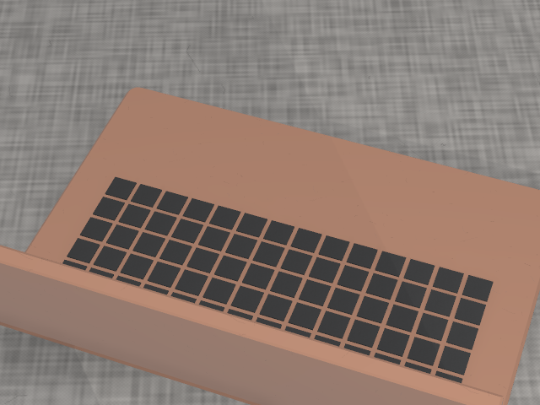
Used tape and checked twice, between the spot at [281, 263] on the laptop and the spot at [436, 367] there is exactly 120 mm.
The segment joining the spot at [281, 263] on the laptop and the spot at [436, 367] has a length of 120 mm.
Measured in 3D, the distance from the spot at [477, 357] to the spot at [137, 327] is 229 mm.
